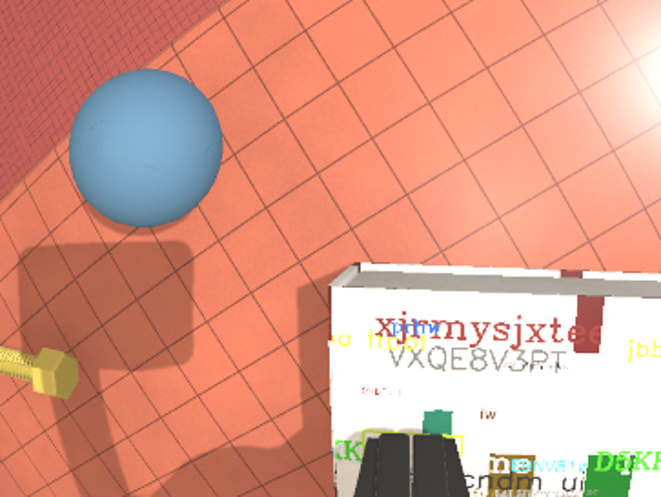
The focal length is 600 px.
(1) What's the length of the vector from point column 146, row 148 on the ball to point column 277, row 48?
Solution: 2.1 in
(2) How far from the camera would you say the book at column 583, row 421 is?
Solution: 5.2 in
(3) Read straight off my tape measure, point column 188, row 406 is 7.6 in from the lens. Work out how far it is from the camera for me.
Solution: 7.6 in
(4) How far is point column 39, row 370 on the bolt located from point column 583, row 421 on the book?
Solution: 6.7 in
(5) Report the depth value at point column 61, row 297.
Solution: 7.8 in
